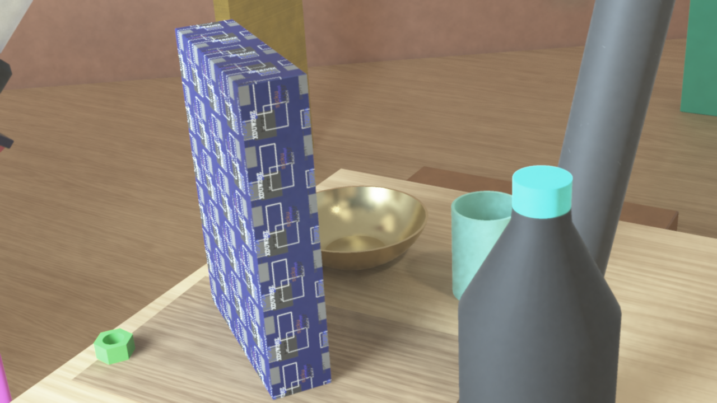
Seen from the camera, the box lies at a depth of 771 millimetres.
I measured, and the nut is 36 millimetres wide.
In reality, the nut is 36 millimetres wide.
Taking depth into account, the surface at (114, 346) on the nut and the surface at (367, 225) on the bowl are 343 millimetres apart.
